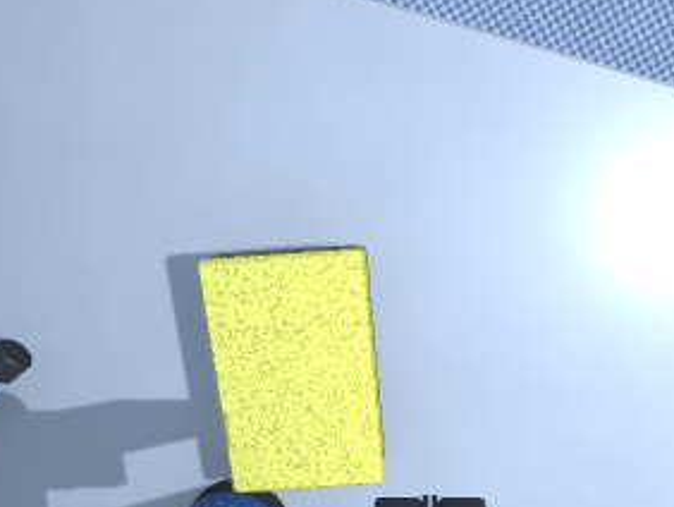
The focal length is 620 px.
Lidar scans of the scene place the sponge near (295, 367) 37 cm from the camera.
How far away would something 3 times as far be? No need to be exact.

111 cm

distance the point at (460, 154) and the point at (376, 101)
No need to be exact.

6 cm

